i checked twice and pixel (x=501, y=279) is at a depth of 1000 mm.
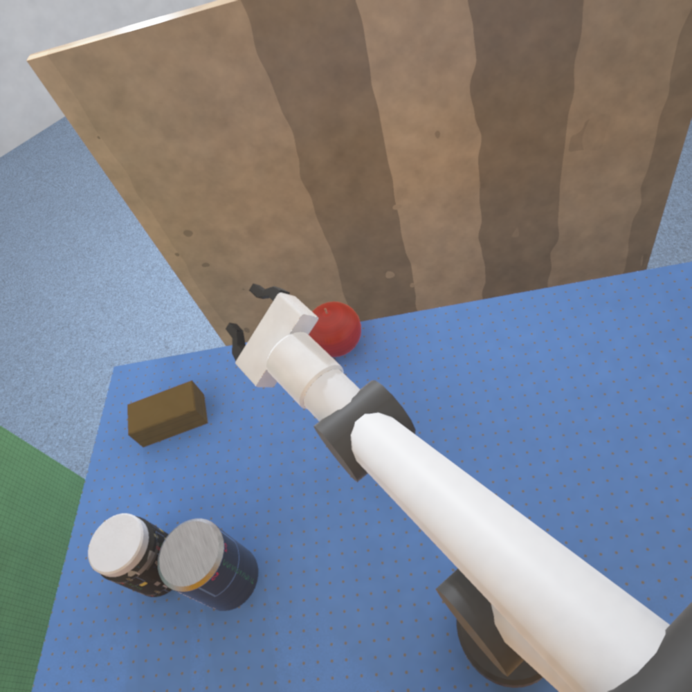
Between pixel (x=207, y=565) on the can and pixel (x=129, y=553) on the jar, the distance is 76 mm.
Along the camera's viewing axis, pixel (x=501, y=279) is 1000 mm out.
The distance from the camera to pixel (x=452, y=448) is 537 mm.
